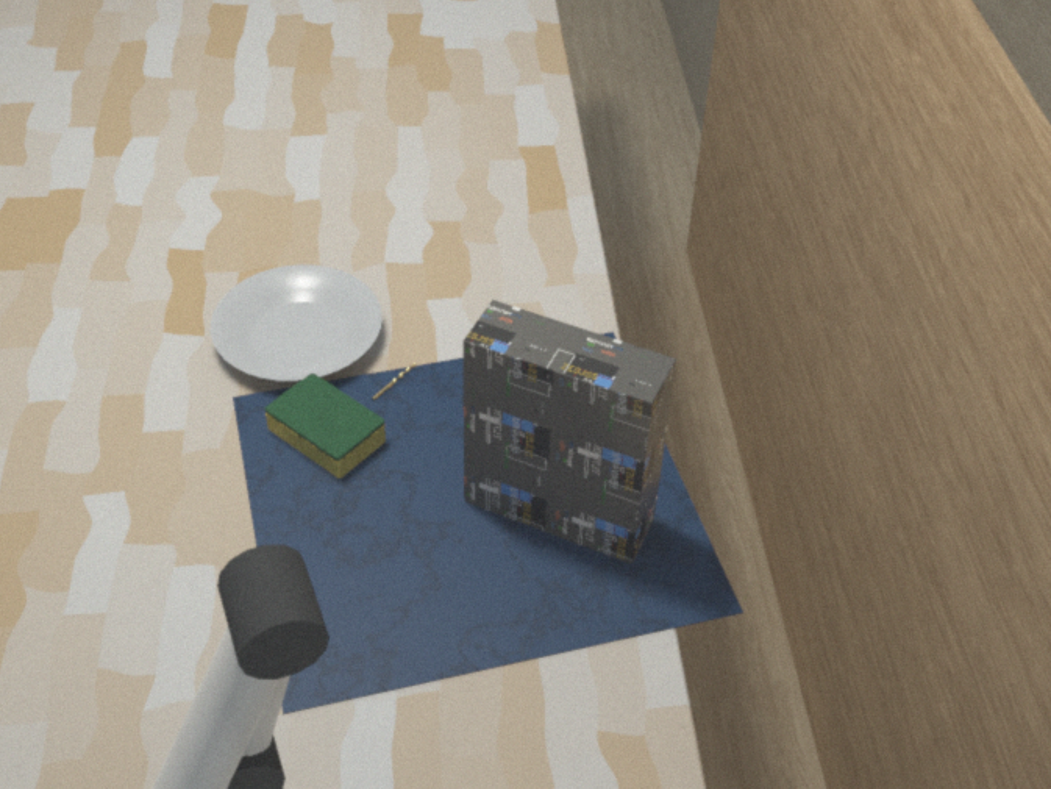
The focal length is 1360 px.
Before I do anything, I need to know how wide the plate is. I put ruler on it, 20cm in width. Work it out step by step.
Actual size = 20.0 cm (as stated)
There's nothing to calculate: the width is 20.0 cm.
